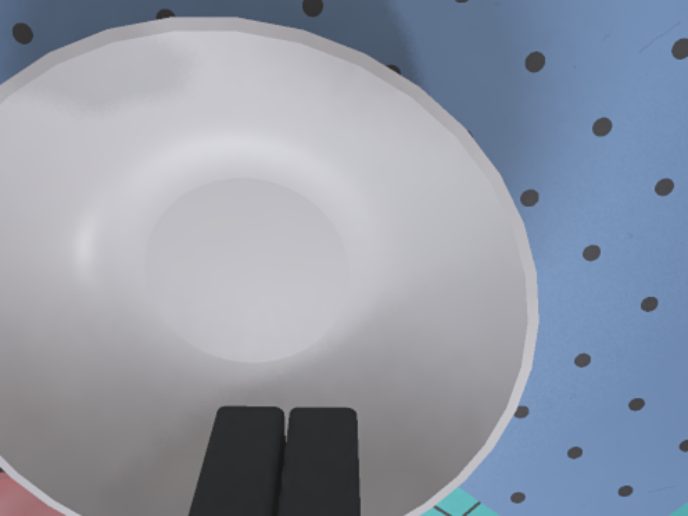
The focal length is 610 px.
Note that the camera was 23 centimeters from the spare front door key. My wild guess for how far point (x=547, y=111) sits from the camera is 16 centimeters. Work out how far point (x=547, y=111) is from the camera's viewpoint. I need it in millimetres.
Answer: Along the camera's viewing axis, point (x=547, y=111) is 191 mm out.
